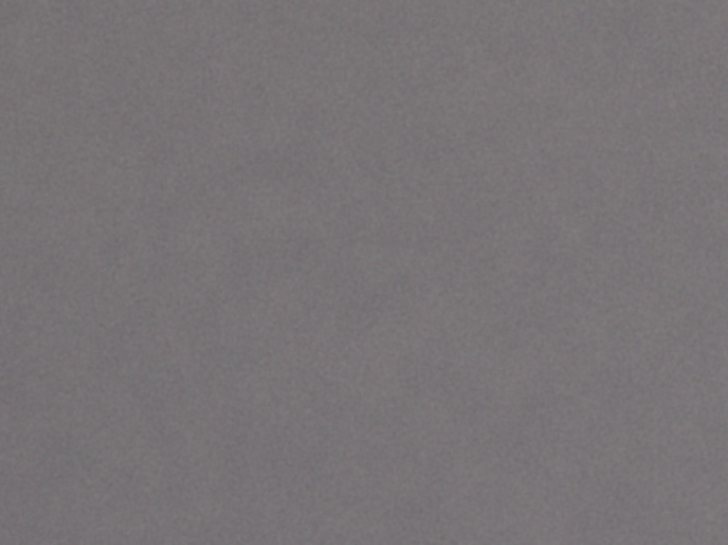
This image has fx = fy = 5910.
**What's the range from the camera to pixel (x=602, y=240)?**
76.6 centimeters

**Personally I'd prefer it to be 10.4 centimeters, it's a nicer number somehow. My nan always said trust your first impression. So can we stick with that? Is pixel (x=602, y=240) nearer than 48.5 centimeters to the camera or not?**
No

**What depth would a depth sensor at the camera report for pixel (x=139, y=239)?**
75.6 centimeters

